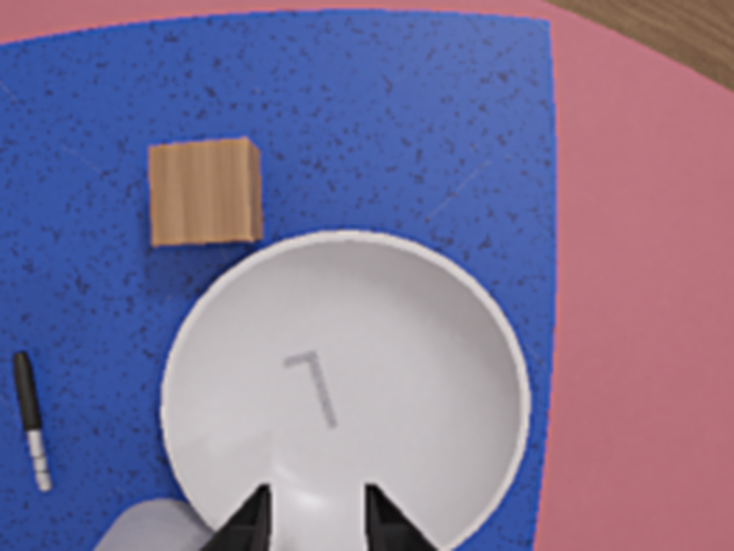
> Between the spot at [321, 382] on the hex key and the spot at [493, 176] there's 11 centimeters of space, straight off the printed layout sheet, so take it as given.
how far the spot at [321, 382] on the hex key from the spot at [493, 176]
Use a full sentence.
The distance from the spot at [321, 382] on the hex key to the spot at [493, 176] is 11 centimeters.
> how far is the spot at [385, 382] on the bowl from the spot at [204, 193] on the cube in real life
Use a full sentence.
A straight line from the spot at [204, 193] on the cube to the spot at [385, 382] on the bowl would be 10 centimeters long.
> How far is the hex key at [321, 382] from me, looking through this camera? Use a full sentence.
Relative to the camera, the hex key at [321, 382] sits at a depth of 24 centimeters.
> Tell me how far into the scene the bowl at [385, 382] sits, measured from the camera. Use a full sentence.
The depth at the bowl at [385, 382] is 24 centimeters.
